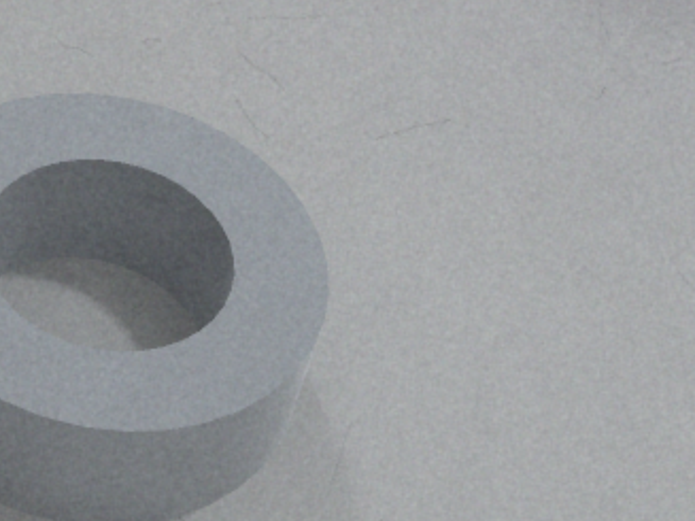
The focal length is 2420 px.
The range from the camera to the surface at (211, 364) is 11.5 in.
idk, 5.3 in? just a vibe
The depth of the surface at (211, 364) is 11.5 in.
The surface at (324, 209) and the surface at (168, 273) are 1.2 in apart.
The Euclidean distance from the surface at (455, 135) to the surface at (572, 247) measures 1 in.
